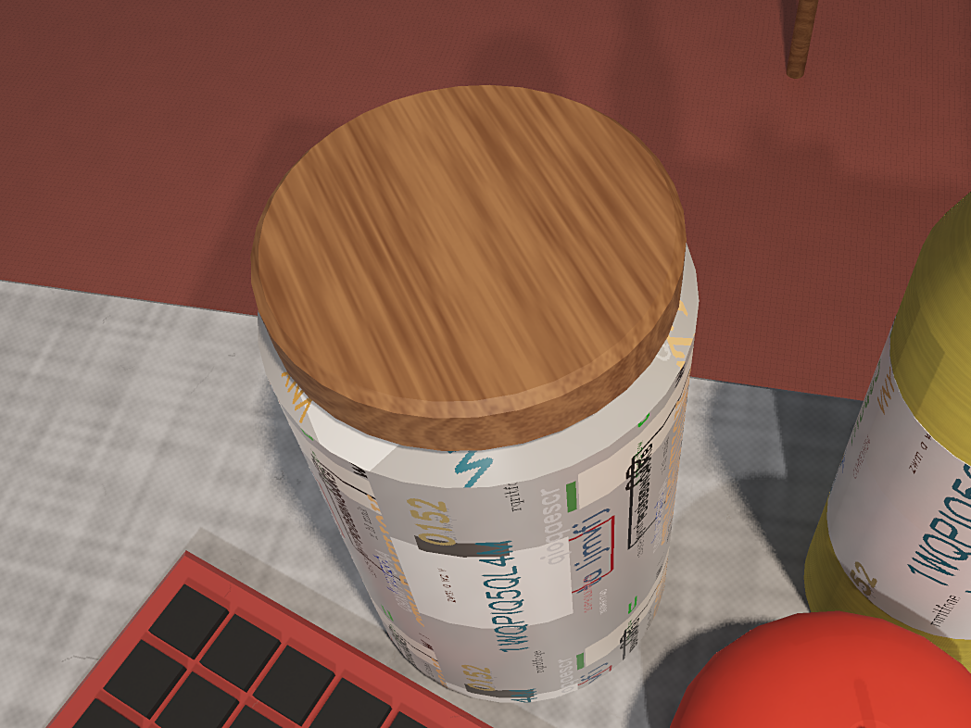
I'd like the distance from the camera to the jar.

Approx. 7 in

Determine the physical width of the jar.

Approx. 3 in

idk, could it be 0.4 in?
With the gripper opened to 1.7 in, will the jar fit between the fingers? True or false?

False

